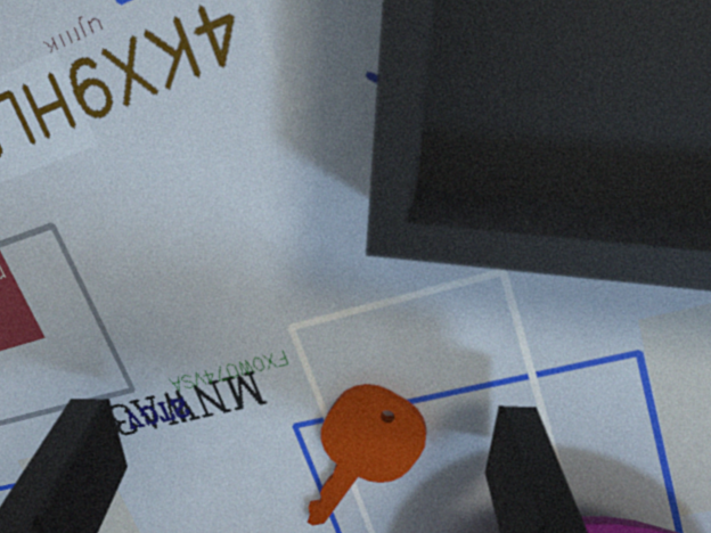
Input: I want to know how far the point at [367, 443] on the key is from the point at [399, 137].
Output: about 95 millimeters
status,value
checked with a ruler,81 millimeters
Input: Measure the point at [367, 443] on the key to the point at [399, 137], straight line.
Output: 81 millimeters
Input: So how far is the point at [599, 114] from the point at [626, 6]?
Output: about 18 millimeters
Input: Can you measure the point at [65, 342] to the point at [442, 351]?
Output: about 96 millimeters
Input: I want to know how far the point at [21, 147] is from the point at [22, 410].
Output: about 73 millimeters
